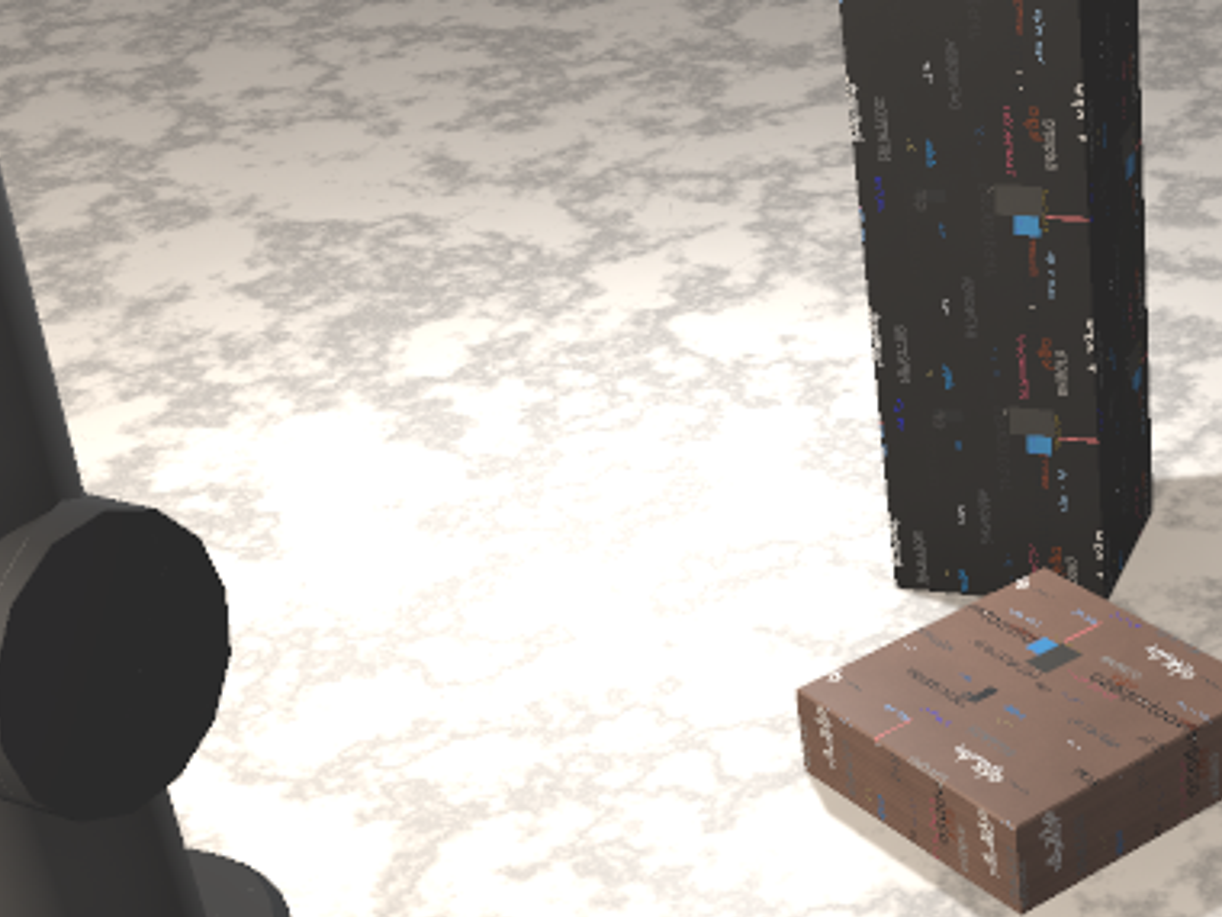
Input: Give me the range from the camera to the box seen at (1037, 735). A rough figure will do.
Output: 74cm
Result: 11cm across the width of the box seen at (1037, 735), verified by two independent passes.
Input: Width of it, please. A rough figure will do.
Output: 11cm
